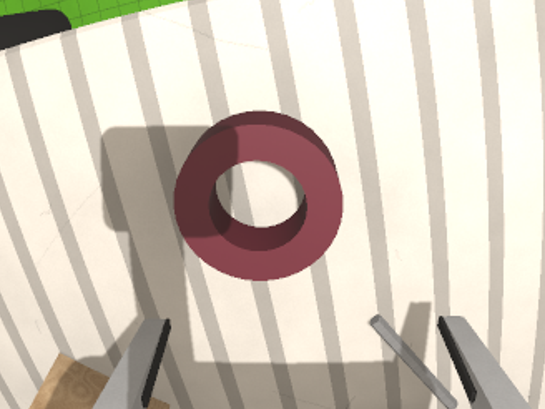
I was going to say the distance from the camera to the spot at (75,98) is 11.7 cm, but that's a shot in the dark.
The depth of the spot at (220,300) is 20.8 cm.
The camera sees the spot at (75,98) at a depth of 17.8 cm.
